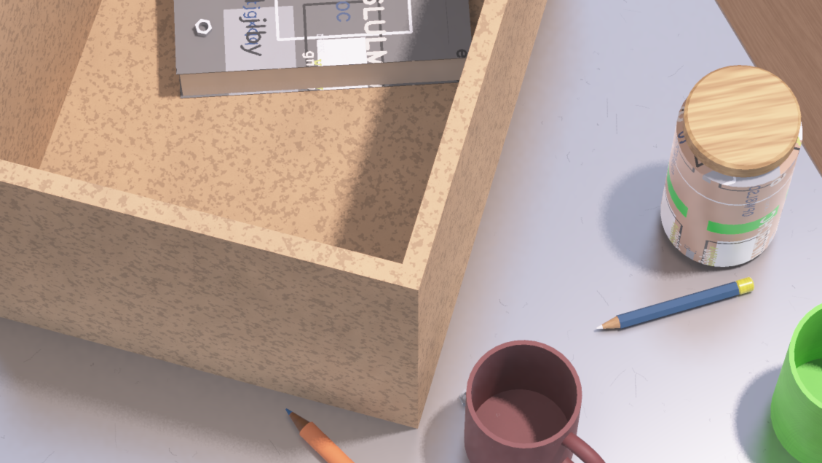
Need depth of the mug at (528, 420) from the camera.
Roughly 1.76 metres.

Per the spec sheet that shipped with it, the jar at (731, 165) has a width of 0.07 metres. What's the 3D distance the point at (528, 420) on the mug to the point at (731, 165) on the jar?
I get 0.2 metres.

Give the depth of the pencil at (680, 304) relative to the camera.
That's 1.69 metres.

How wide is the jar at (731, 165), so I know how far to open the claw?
I'll go with the given 0.07 metres.

